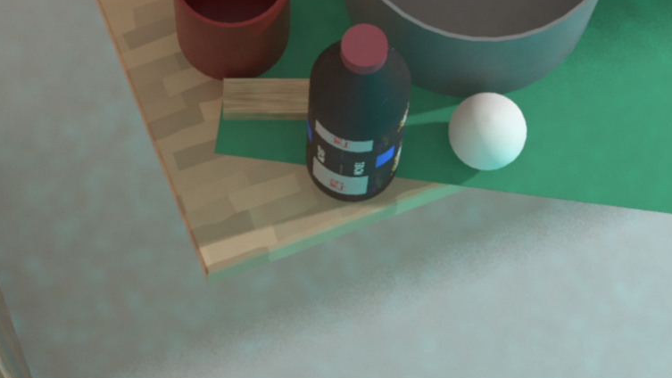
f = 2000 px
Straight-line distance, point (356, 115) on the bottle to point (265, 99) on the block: 0.6 ft.
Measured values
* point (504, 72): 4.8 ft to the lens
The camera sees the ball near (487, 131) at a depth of 4.7 ft.
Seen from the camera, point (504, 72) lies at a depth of 4.8 ft.
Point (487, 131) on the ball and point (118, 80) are 3.2 ft apart.
